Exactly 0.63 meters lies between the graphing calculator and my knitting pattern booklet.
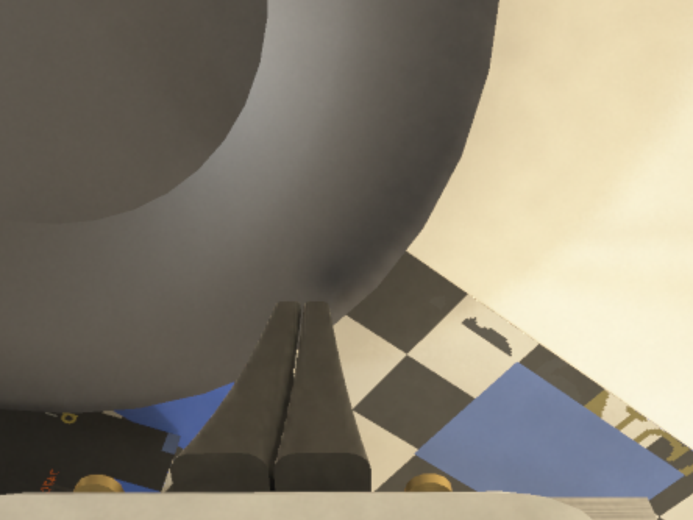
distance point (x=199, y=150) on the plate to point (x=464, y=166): 0.049 meters
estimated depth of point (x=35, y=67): 0.121 meters
